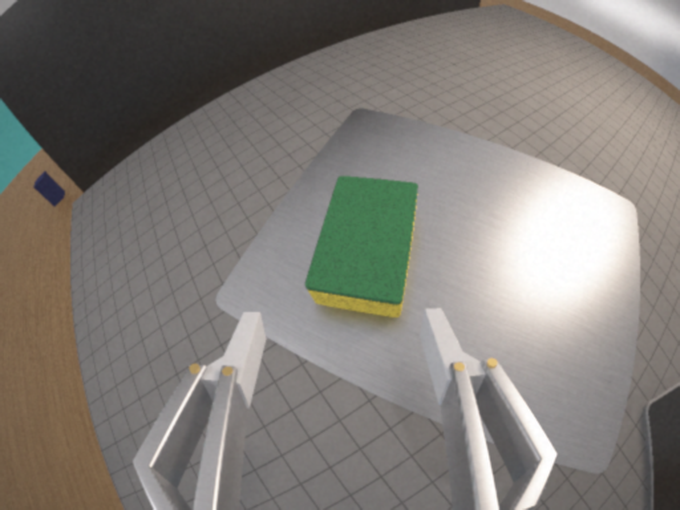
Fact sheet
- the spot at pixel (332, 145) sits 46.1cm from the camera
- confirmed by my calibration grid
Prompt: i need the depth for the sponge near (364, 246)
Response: 30.9cm

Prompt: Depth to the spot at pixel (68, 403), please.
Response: 131.3cm

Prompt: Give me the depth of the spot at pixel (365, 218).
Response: 32.6cm

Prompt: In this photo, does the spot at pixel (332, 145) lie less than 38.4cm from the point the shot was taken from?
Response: Nope

